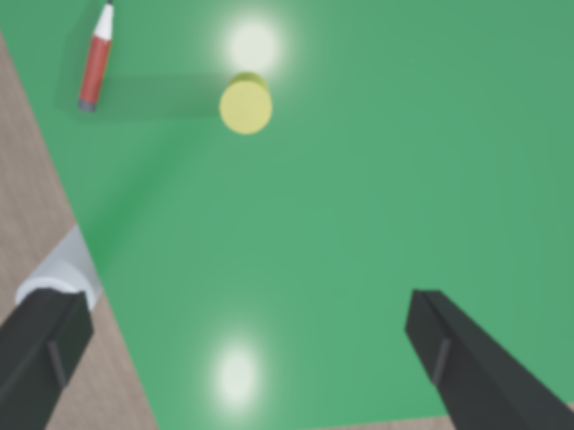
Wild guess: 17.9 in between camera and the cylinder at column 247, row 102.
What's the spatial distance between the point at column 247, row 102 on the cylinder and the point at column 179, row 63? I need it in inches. 4.3 in.
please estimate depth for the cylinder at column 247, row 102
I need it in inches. 13.6 in.
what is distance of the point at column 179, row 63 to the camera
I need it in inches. 15.9 in.
